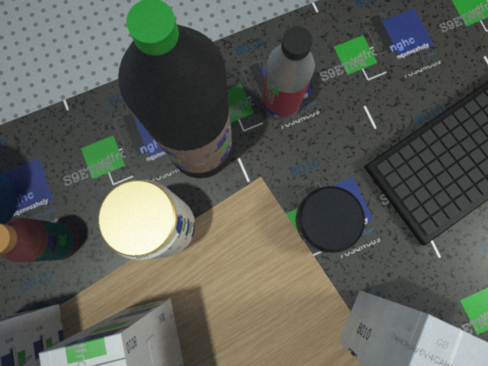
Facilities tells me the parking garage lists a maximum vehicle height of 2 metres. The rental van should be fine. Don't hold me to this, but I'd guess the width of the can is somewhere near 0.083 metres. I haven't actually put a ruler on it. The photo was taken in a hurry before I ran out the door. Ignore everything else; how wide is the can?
~0.086 metres
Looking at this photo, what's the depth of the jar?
~0.388 metres
